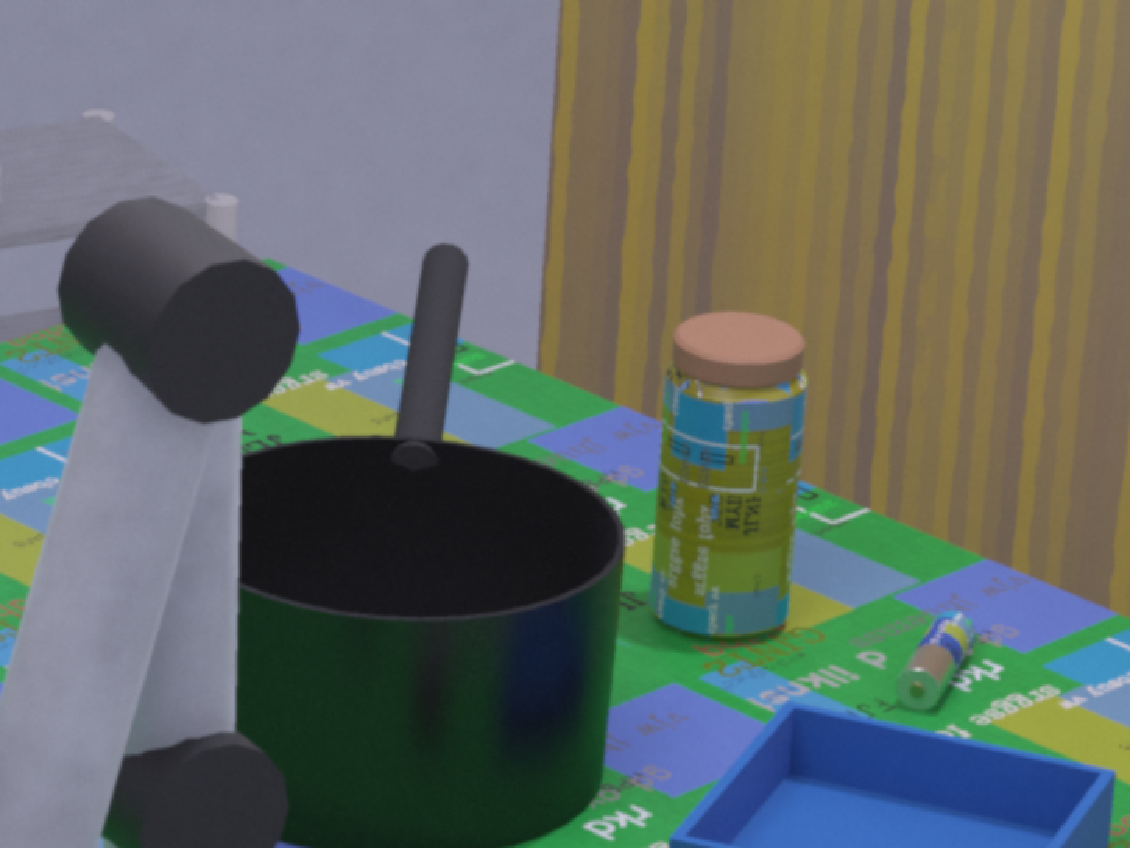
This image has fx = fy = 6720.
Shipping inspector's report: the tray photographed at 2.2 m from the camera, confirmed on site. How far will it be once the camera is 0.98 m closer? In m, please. 1.22 m
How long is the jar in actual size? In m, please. 0.11 m
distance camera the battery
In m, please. 2.3 m
